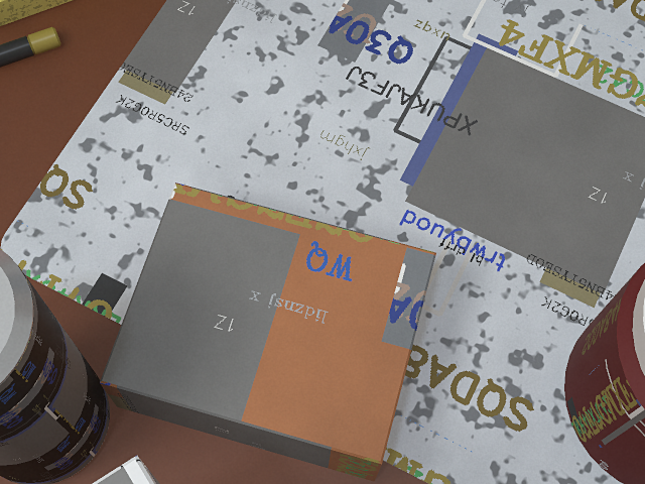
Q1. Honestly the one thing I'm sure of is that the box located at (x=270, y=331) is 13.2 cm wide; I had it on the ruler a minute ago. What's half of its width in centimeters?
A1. 6.6

